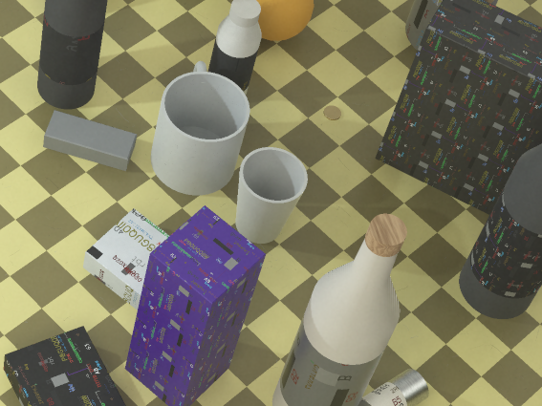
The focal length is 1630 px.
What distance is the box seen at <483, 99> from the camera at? Roughly 1.56 meters.
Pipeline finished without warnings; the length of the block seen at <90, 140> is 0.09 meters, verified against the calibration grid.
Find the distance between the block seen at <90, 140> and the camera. Roughly 1.66 meters.
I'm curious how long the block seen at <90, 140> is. 0.09 meters.
